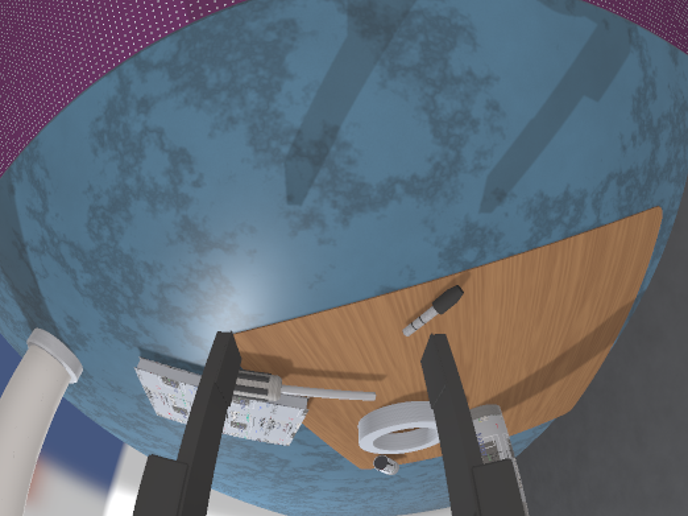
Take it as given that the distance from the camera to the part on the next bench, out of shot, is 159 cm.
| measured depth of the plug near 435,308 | 18 cm |
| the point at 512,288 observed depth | 18 cm |
